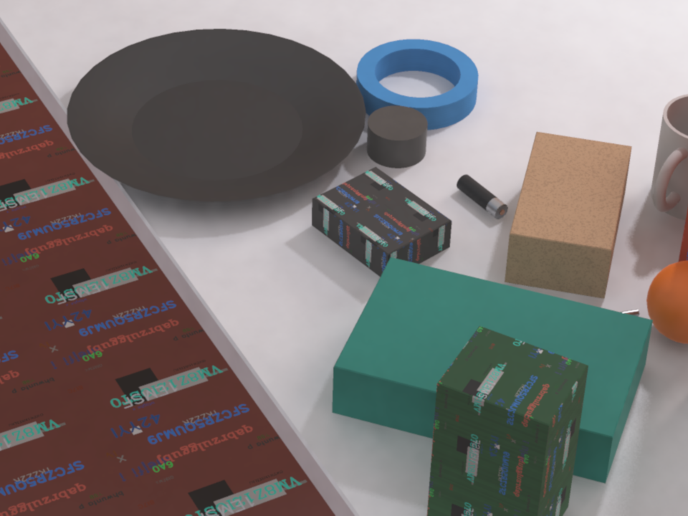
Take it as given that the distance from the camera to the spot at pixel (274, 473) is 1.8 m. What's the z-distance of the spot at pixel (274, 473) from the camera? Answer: 1.8 m
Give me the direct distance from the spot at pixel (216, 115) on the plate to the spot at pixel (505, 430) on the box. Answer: around 0.4 m
